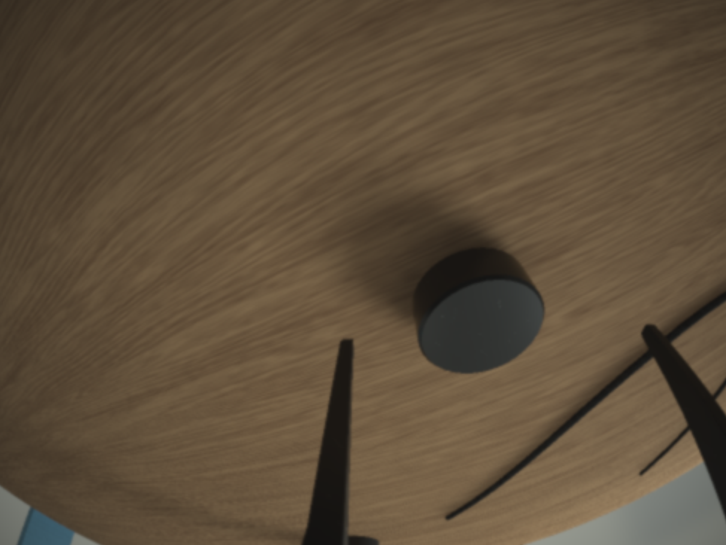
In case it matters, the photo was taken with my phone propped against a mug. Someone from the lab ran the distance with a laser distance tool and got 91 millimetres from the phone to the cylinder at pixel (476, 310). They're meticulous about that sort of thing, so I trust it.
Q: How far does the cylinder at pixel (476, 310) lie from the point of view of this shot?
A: 91 millimetres
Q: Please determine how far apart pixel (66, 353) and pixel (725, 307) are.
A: 318 millimetres
